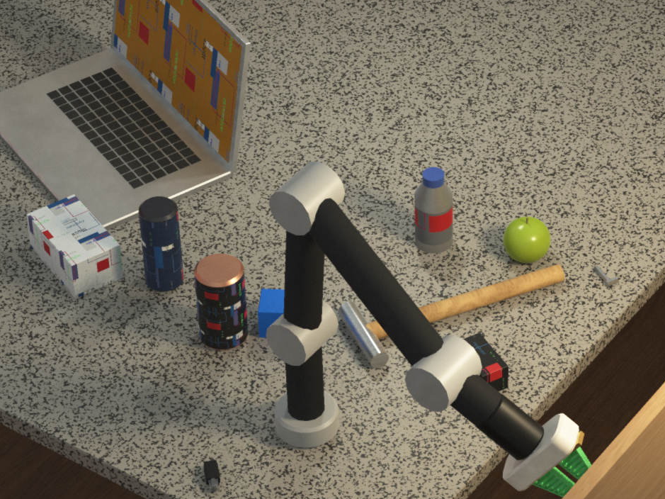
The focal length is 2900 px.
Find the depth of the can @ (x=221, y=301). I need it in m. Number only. 3.83
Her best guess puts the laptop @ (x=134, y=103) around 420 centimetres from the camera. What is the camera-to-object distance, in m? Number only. 4.28
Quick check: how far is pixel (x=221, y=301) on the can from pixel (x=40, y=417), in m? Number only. 0.28
